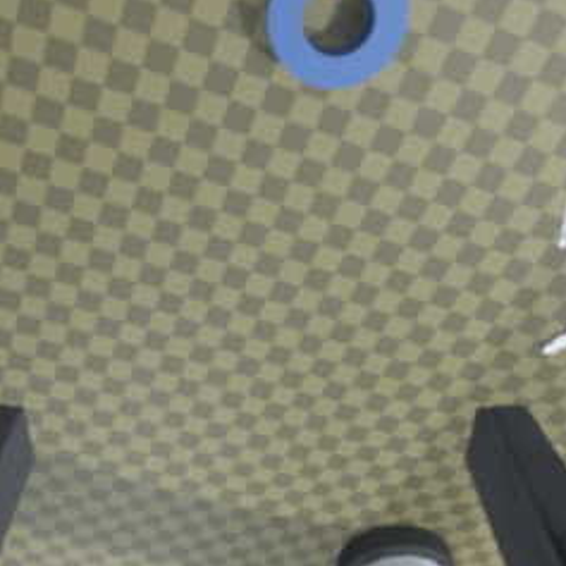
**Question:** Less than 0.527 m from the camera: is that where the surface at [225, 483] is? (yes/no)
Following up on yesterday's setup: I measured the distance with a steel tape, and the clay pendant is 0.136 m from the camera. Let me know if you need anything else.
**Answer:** yes

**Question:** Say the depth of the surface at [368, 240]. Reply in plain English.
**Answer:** About 0.346 m from the camera.

